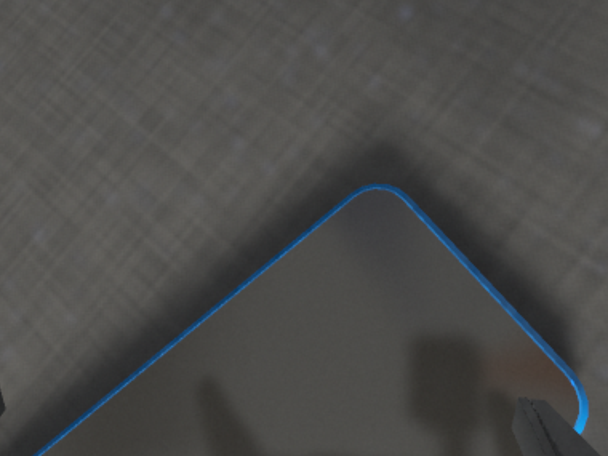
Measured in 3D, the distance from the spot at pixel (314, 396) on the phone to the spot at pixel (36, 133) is 12.3 cm.
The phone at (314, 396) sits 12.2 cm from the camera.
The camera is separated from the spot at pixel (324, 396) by 12.2 cm.
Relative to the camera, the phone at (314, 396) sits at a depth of 12.2 cm.
